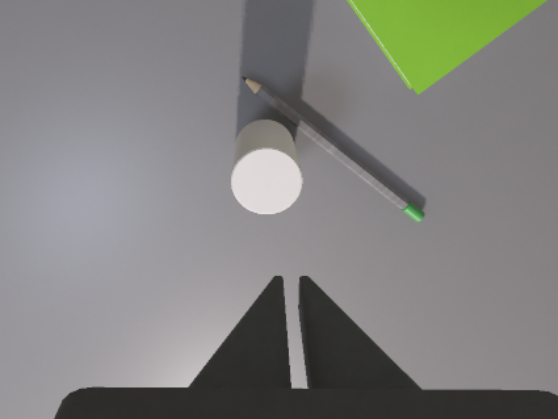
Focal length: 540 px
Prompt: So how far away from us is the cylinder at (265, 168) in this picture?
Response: Maybe 10.4 in.

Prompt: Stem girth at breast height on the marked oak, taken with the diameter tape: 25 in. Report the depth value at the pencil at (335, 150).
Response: About 12.5 in from the camera.

